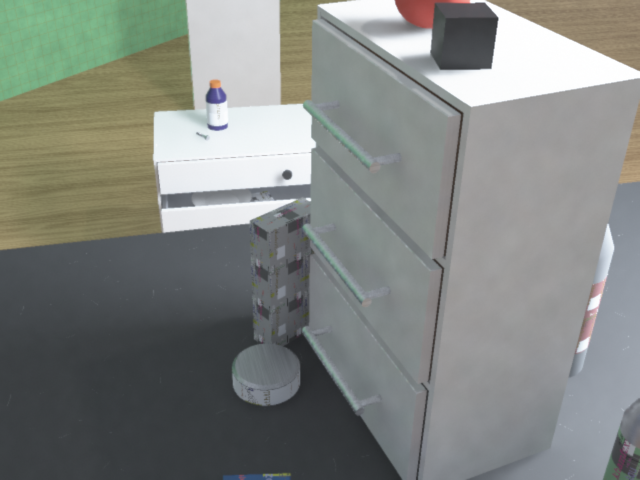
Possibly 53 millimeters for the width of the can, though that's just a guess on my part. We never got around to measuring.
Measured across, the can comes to 83 millimeters.
